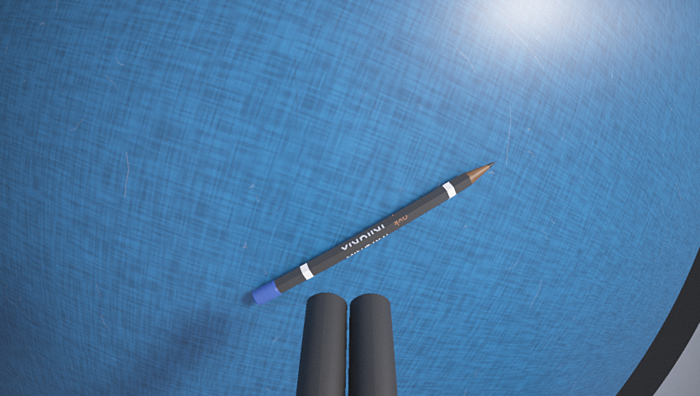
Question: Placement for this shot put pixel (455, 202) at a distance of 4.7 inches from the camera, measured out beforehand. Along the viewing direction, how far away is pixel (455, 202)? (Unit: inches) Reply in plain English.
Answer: Seen from the camera, pixel (455, 202) lies at a depth of 4.7 inches.

